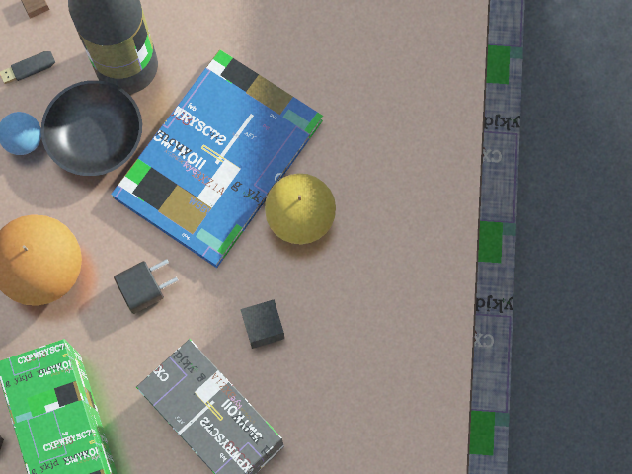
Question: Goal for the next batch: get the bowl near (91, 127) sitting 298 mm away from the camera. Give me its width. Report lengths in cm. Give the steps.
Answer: Depth ≈ 121.3 cm
Edges: (41, 127), (141, 127)
Size in the image = 141 - 41 = 100 px
Focal length ≈ 1320 px
Actual size = depth * size in the image / focal length = 121.3 * 100 / 1320 = 9.2 cm
